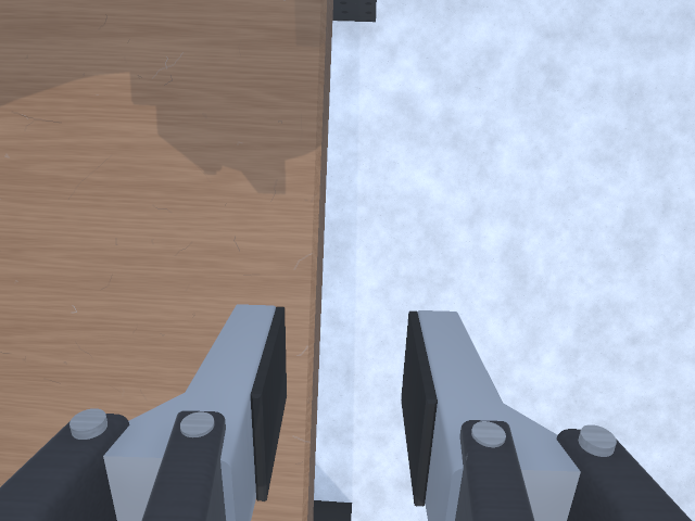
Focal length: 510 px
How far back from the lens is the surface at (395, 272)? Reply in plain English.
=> Approximately 1065 millimetres.
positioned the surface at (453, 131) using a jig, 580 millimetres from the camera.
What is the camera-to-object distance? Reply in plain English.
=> Depth: 580 millimetres.
